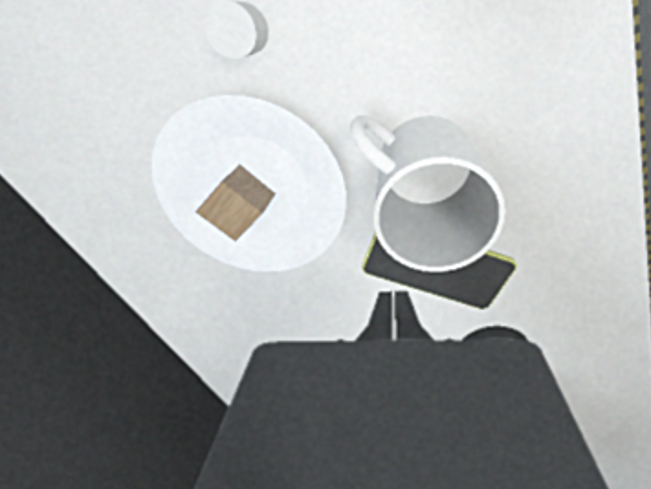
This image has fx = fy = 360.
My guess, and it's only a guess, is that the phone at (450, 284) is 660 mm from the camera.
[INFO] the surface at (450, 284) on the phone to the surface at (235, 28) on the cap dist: 300 mm
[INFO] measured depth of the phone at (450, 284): 369 mm
